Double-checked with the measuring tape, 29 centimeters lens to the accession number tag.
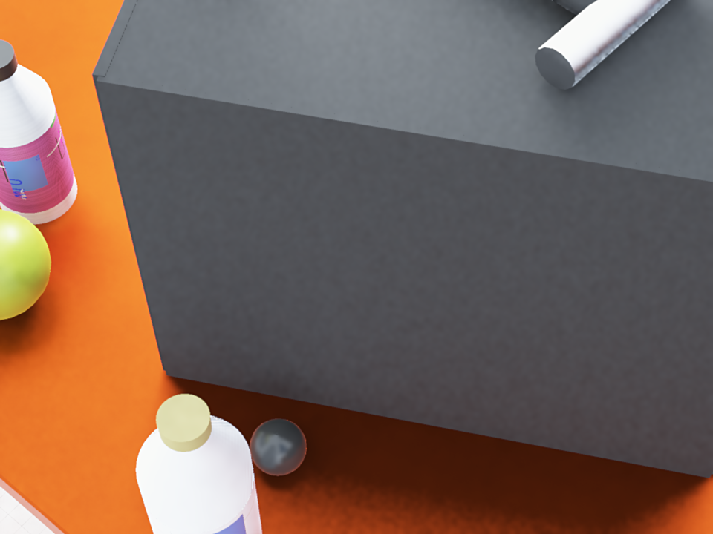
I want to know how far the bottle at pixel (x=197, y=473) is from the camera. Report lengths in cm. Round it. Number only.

75

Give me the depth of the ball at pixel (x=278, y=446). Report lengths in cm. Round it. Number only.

91

